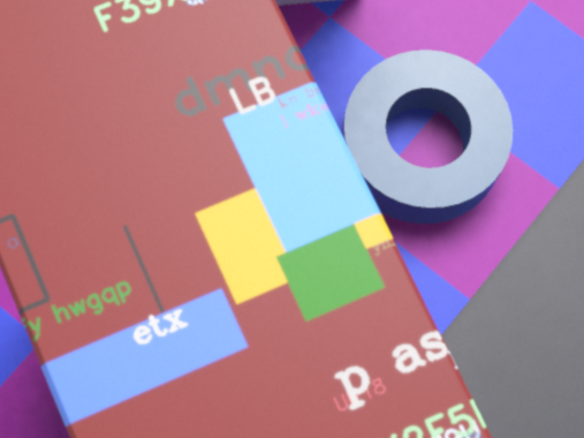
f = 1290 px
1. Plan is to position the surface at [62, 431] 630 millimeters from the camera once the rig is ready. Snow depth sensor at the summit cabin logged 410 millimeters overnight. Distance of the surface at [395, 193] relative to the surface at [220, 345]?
301 millimeters
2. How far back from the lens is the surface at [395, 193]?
472 millimeters
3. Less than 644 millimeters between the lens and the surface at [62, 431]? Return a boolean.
True
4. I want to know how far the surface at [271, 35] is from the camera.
191 millimeters
